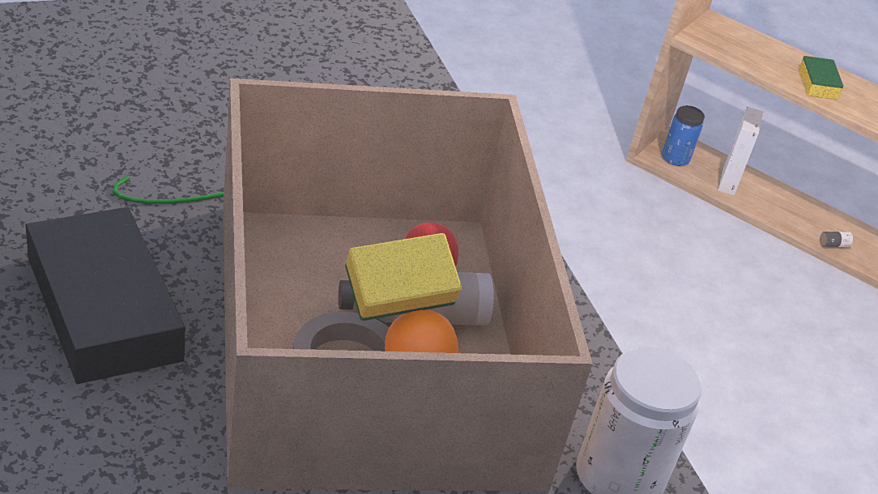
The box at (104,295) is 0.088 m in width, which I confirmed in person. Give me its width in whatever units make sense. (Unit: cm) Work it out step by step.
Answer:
True size = 8.8 cm (as stated)
So the width is 8.8 cm.
